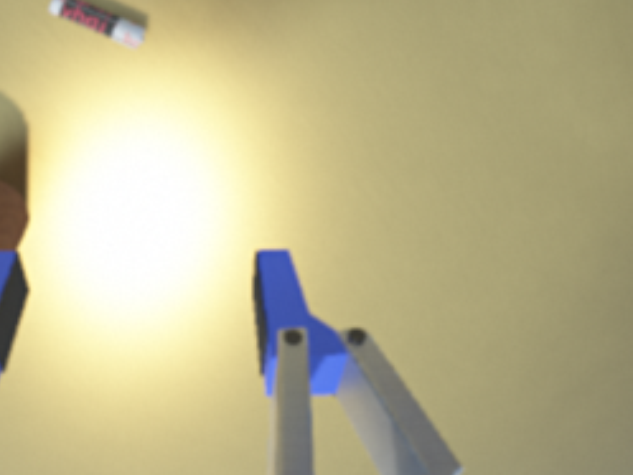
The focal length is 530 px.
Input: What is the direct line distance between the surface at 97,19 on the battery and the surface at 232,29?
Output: About 61 millimetres.
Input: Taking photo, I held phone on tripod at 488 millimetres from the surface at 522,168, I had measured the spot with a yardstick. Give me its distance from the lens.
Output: 488 millimetres.
